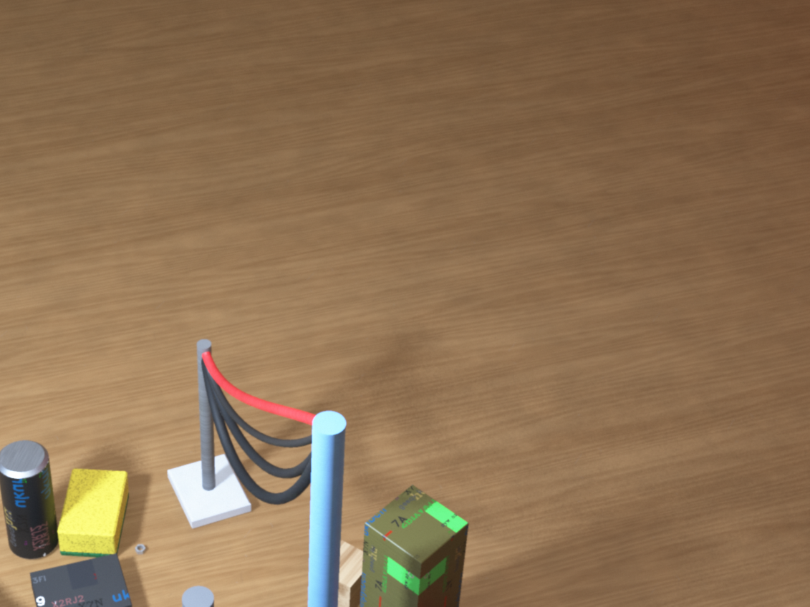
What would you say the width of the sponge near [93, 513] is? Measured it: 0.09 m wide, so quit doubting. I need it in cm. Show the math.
Actual size ≈ 9.0 cm (as stated)
Answer: 9.0 cm
